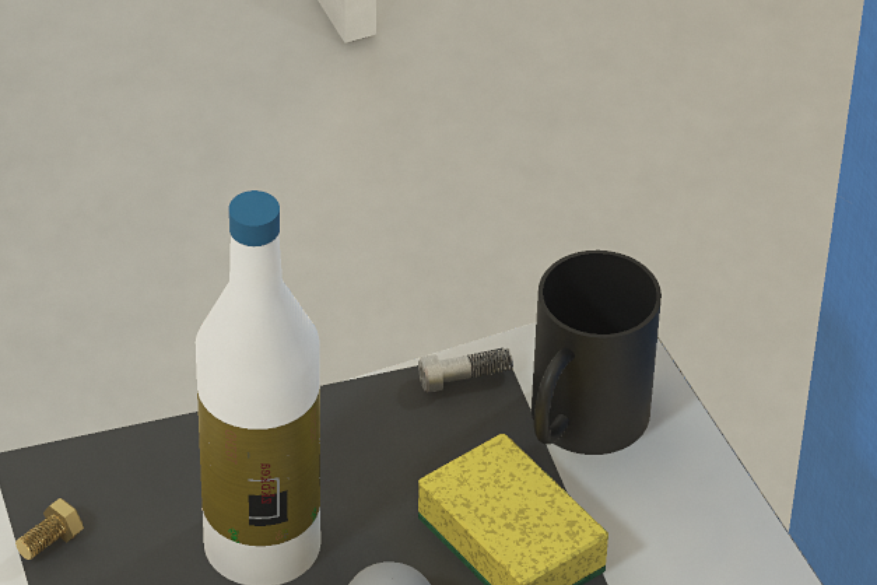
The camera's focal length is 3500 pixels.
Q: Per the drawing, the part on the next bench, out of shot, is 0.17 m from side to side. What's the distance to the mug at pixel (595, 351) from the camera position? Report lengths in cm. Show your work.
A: True size ≈ 7.8 cm
Endpoints: (534, 349), (654, 356)
Apparent size = √((654 − 534)² + (356 − 349)²) = 120 px
Depth = focal length × true size ÷ apparent size = 3500 × 7.8 ÷ 120 = 227.5 cm
